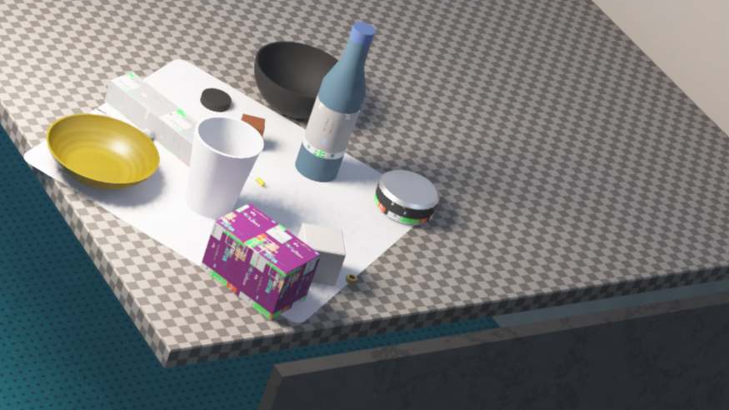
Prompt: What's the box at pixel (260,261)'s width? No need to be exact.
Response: around 0.1 m

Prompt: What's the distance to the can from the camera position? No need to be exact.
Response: around 2.9 m

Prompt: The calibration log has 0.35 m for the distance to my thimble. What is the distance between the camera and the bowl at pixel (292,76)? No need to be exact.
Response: around 3.1 m

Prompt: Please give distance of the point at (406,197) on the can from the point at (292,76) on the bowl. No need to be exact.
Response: around 0.3 m

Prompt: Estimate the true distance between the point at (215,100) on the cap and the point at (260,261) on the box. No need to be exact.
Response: around 0.4 m

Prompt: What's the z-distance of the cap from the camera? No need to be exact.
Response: around 3 m

